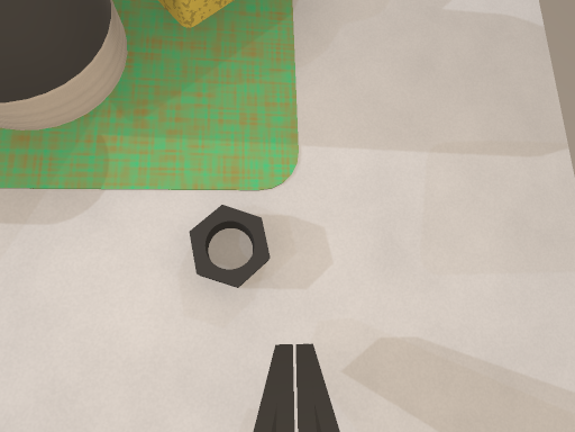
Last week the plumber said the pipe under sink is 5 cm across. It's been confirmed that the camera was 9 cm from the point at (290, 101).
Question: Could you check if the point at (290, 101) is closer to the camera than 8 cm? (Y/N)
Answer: N

